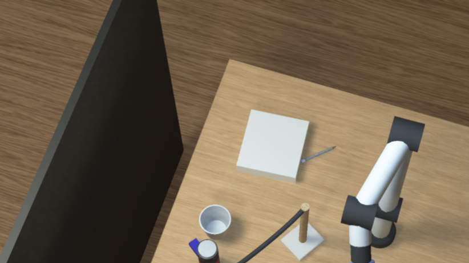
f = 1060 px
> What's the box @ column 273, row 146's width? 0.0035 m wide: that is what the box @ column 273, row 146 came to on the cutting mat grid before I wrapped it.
About 0.16 m, going by the photo. Is 0.0035 m a typo?
